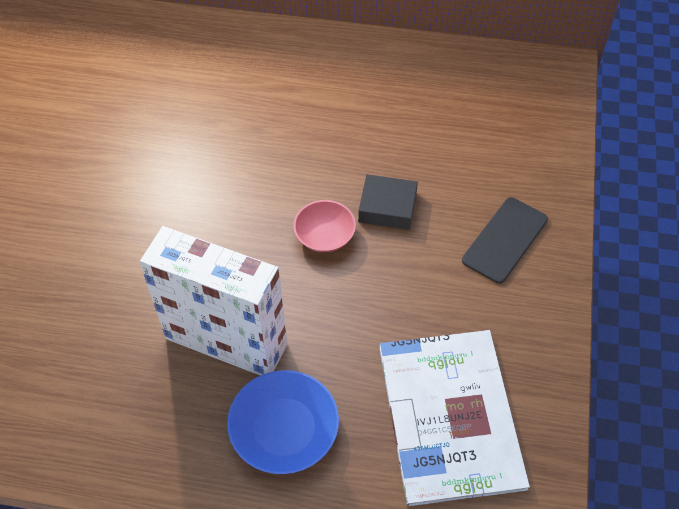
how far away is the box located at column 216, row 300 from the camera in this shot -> around 45 in
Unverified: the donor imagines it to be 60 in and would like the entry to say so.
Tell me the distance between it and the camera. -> around 45 in
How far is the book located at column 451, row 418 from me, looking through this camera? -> around 48.3 in
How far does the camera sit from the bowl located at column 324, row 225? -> around 55.6 in
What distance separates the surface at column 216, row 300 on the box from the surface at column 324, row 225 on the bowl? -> around 12.4 in
